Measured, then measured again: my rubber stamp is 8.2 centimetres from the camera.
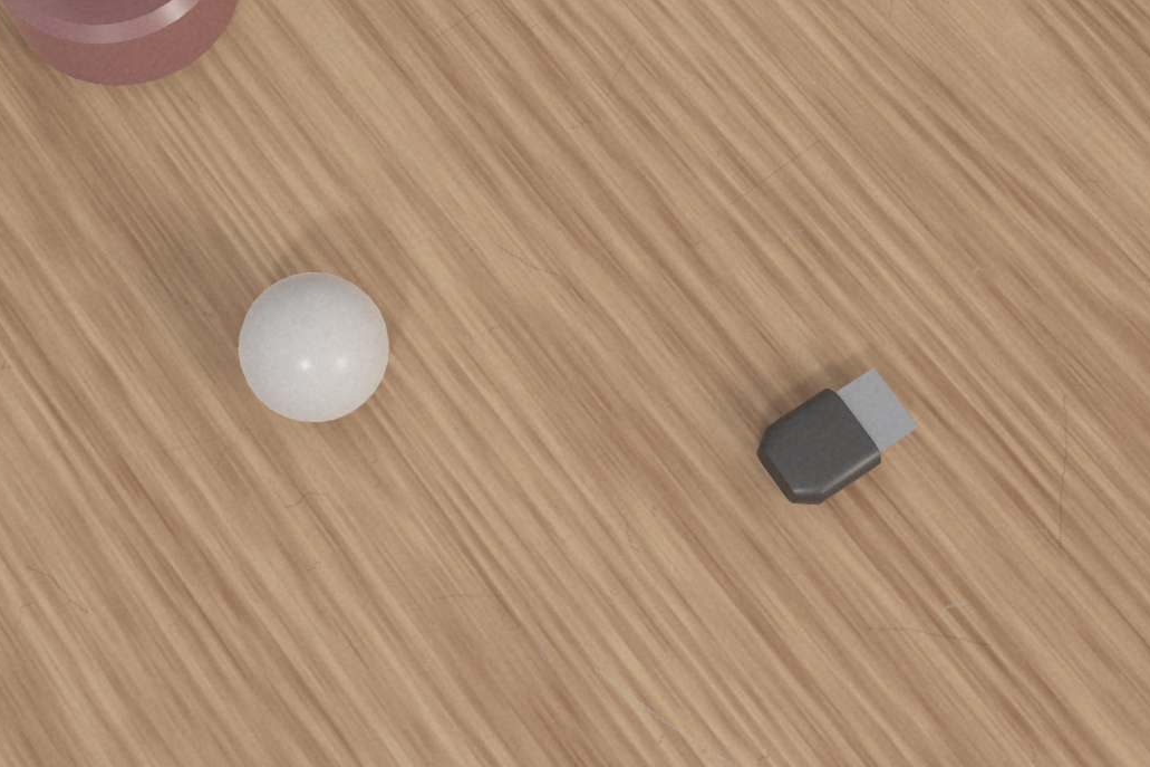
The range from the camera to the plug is 41 centimetres.
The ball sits 39 centimetres from the camera.
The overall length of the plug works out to 4 centimetres.
